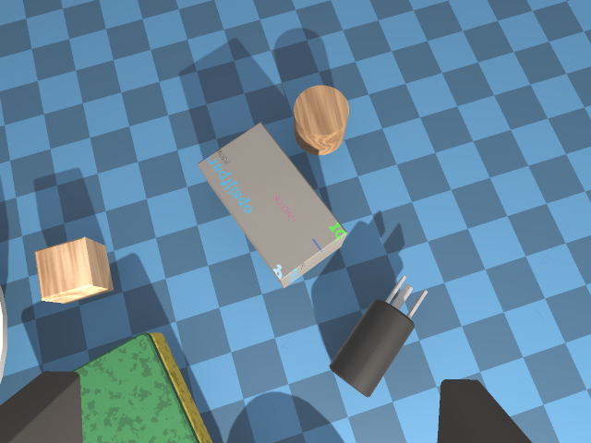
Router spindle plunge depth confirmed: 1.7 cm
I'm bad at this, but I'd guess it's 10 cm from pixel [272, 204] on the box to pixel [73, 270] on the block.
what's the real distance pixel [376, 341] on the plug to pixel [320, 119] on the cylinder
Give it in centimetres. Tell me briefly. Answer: It's about 12.1 cm.
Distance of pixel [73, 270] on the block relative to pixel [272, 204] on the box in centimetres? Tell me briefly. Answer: About 10.8 cm apart.
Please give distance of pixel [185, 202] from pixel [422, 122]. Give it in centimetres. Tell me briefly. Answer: 15.4 cm
